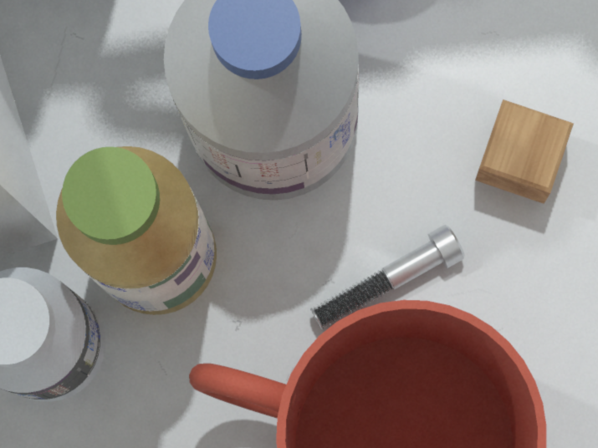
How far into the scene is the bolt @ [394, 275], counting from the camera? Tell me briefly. Approximately 75.9 cm.
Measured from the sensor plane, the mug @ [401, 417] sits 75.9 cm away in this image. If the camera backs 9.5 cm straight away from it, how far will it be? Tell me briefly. It works out to 85.4 cm.
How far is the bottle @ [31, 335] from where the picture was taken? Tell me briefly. The camera is 67.8 cm from the bottle @ [31, 335].
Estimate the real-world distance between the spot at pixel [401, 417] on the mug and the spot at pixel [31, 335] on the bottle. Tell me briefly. It comes to 15.9 cm.
